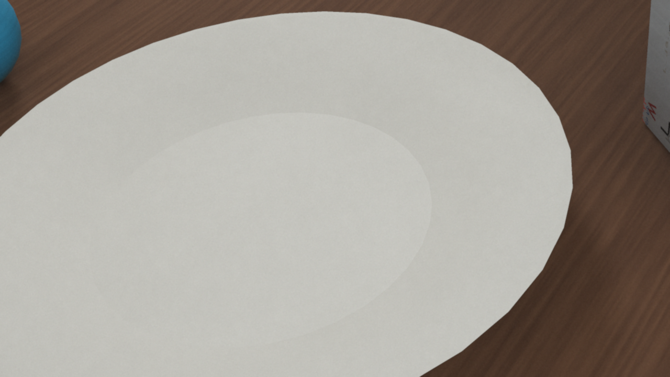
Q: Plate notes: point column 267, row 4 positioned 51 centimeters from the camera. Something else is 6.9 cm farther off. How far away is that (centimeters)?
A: It works out to 57.9 cm.
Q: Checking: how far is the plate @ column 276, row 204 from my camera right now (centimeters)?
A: That's 37.5 cm.
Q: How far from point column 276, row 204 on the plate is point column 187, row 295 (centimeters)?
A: 5.4 cm
